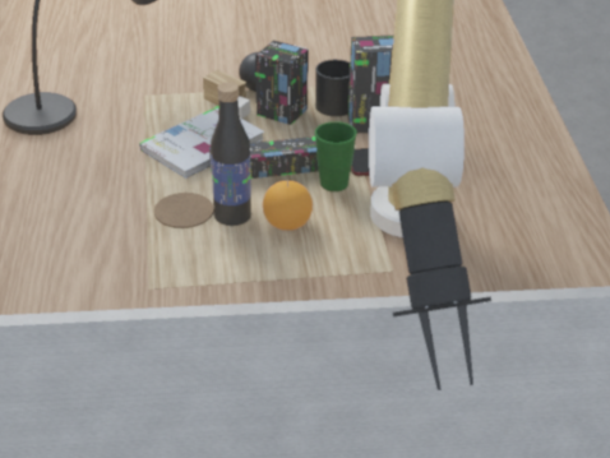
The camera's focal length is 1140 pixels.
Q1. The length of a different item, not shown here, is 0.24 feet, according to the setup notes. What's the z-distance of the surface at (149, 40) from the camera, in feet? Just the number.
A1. 7.5

